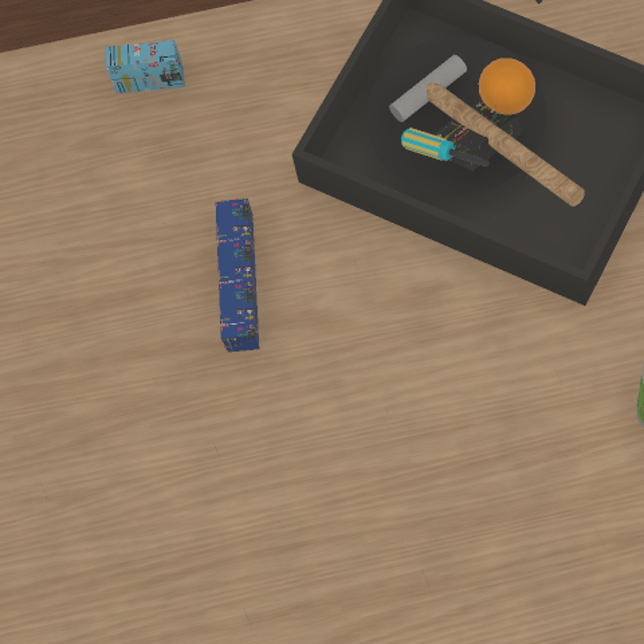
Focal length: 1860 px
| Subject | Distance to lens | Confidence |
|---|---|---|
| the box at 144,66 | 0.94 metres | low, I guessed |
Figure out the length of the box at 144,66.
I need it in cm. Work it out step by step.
Distance from the camera ≈ 235.5 cm
Edges: (108, 70), (181, 63)
Size in the image = √((181 - 108)² + (70 - 63)²) = 73 px
True size = distance from the camera · size in the image / focal length = 235.5 · 73 / 1860 = 9.2 cm
